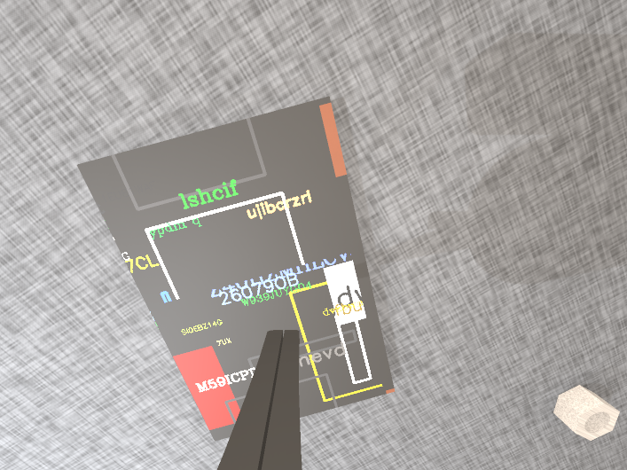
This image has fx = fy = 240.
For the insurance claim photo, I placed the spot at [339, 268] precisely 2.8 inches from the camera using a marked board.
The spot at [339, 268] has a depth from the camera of 2.8 inches.
